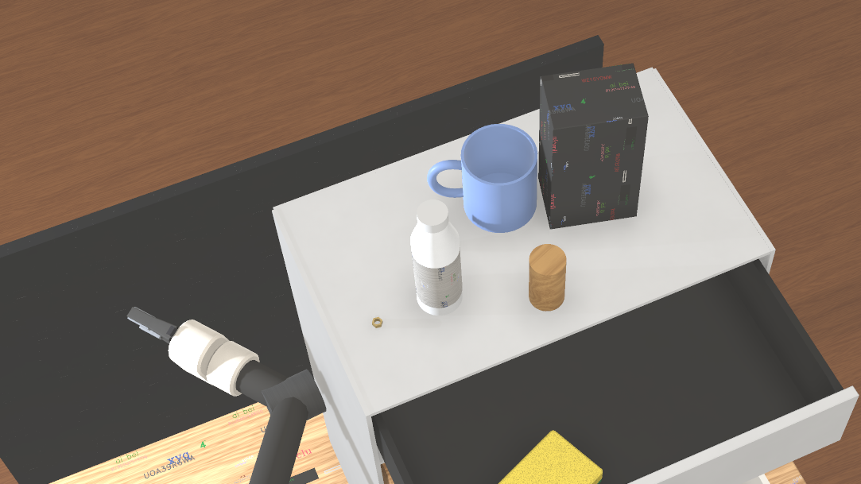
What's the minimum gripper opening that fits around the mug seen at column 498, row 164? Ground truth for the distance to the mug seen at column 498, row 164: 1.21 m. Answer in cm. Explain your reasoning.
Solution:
Distance: about 121.0 cm (as stated)
Edge pixels: (464, 209), (533, 141)
Apparent span = sqrt((533 - 464)^2 + (209 - 141)^2) = 97 px
Focal length: about 1480 px
True span = distance * apparent span / focal length = 121.0 * 97 / 1480 = 7.9 cm
